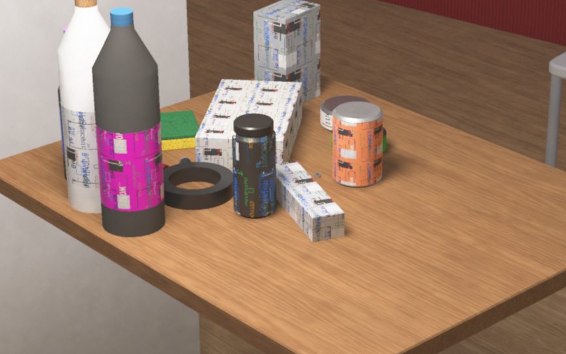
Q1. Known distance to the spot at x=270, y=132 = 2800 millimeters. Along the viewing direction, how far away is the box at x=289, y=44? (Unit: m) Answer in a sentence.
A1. It's 3.28 metres away.

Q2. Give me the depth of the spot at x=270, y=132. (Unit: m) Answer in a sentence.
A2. It's 2.8 metres, as stated.

